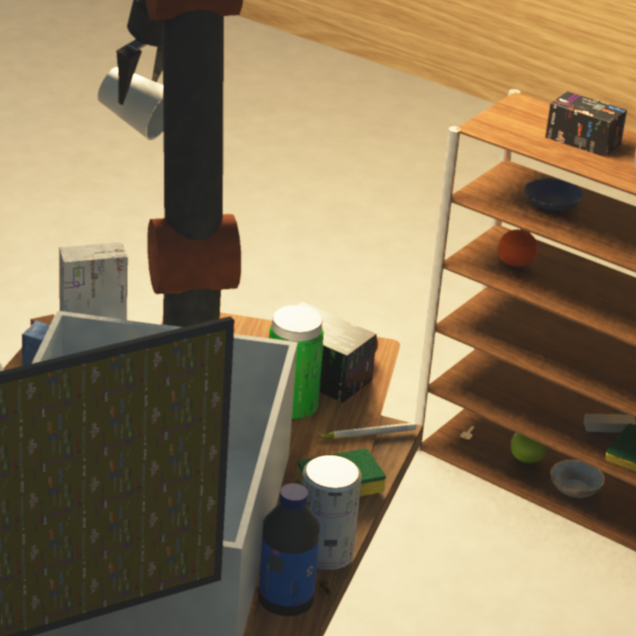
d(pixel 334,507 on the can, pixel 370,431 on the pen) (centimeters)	29
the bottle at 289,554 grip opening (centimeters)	6
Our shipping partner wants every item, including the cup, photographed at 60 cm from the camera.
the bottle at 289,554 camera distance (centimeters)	204
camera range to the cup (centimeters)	276
